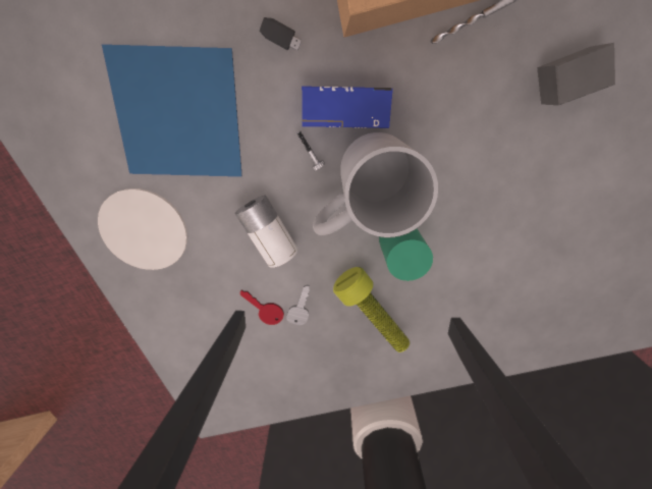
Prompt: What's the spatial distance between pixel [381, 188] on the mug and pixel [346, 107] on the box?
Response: 8.2 cm.

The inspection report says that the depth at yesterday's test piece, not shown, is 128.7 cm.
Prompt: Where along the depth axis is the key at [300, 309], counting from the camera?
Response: 37.1 cm.

